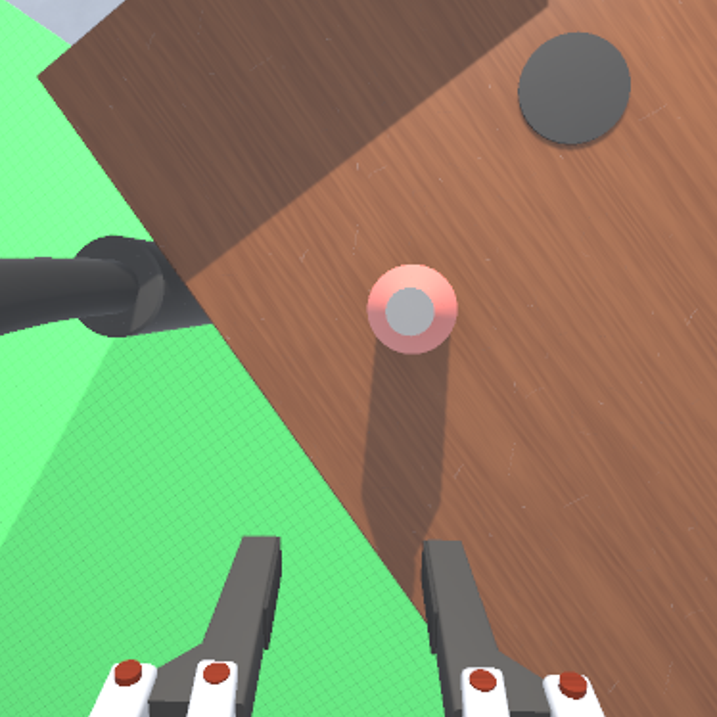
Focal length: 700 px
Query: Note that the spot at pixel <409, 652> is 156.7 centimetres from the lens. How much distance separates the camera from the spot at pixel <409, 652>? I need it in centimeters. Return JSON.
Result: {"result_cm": 156.7}
